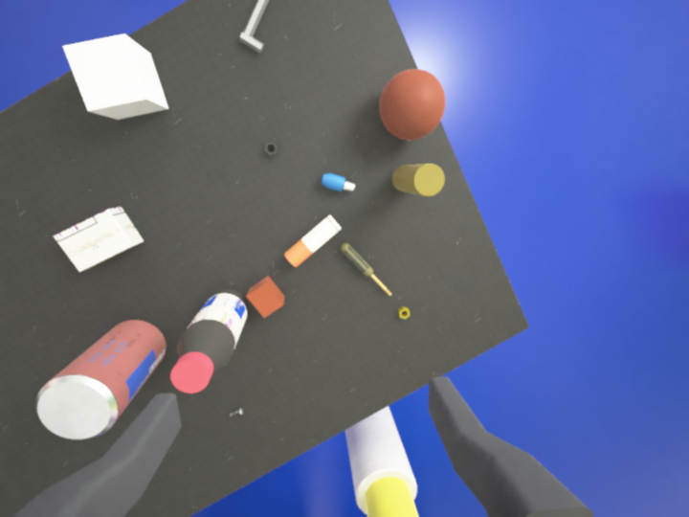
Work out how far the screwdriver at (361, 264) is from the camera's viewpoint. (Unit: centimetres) Approximately 41.3 centimetres
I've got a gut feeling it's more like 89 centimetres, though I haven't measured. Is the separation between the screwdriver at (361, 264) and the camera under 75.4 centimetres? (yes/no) Yes
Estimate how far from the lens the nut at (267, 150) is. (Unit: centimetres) Approximately 37.4 centimetres
